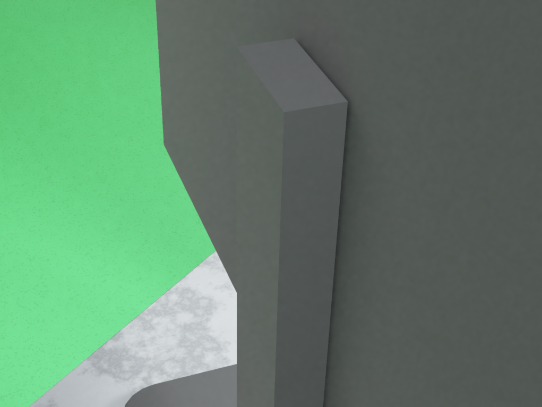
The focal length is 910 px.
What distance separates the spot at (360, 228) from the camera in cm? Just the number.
34.9

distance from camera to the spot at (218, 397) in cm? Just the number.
57.2

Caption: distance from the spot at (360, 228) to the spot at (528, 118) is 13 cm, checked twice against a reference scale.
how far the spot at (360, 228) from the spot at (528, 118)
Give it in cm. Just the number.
13

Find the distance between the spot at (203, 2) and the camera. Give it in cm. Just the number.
51.9

